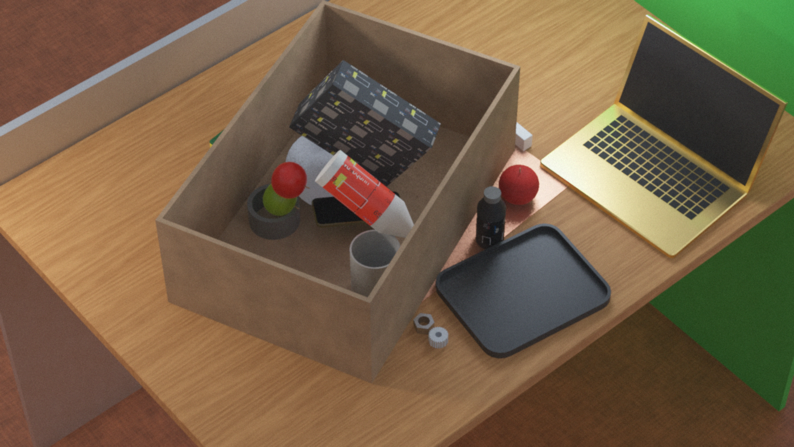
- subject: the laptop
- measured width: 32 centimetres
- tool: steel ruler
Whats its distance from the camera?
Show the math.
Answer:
Real size = 32.0 cm (given)
Edges: (615, 99), (747, 193)
Apparent size = sqrt((747 - 615)^2 + (193 - 99)^2) = 162 px
Focal length ≈ 1830 px
Depth = focal length * real size / apparent size = 1830 * 32.0 / 162 = 361.5 cm
